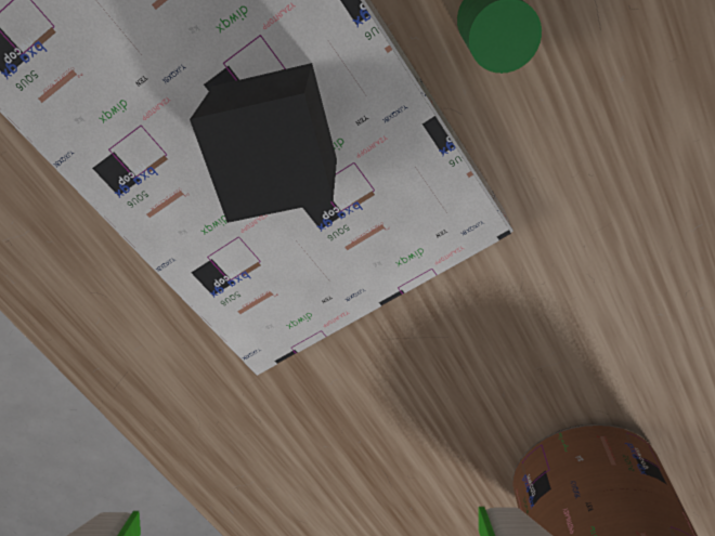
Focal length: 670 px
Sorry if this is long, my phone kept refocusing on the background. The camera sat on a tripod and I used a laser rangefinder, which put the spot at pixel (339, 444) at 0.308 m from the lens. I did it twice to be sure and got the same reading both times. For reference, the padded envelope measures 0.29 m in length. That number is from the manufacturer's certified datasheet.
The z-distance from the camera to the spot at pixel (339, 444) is 0.308 m.
